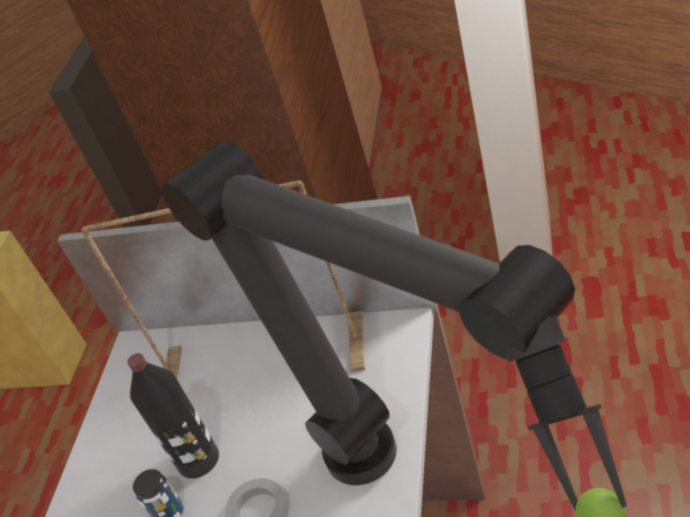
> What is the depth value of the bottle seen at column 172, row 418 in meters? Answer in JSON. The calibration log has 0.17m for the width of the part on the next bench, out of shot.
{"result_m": 1.572}
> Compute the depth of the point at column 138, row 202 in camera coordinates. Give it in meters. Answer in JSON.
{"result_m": 3.595}
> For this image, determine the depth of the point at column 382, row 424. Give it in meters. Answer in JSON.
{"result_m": 1.562}
